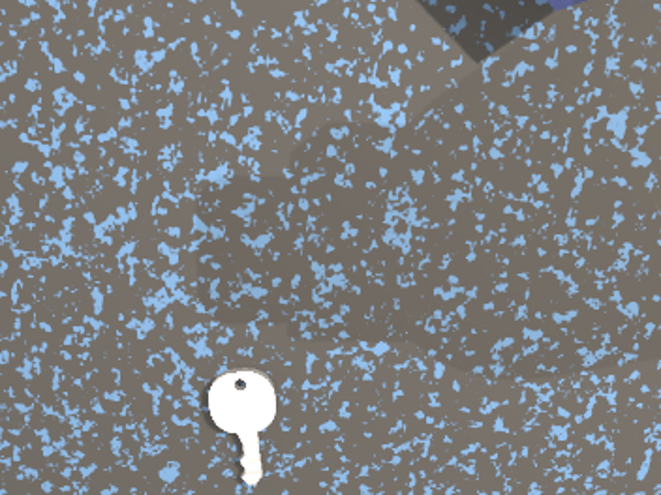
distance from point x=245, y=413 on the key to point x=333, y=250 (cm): 6
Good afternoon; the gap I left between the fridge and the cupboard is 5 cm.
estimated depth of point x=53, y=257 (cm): 22
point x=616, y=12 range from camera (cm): 21
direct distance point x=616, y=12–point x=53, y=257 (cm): 18
